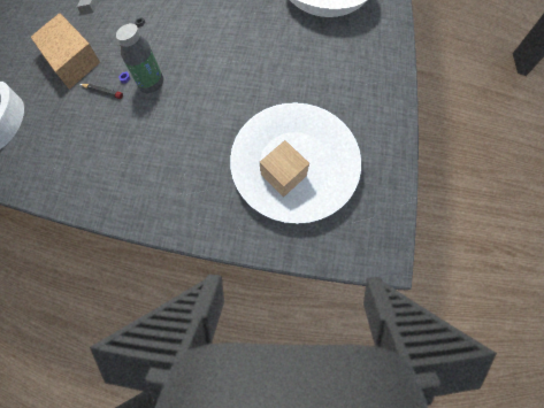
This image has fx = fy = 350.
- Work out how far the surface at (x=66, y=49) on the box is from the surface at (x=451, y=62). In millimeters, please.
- They're about 1560 mm apart.
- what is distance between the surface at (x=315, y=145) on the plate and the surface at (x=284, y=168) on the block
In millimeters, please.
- It comes to 78 mm.
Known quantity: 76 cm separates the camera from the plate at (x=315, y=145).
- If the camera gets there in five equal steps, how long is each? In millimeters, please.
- Going by the figure you gave, it's 152 mm.
